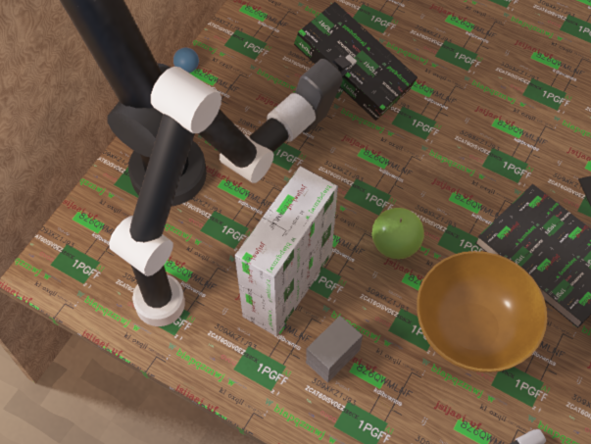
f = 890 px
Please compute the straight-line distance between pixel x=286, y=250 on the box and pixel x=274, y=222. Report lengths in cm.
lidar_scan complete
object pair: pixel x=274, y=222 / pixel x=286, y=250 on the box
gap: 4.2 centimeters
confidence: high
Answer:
4.2 centimeters
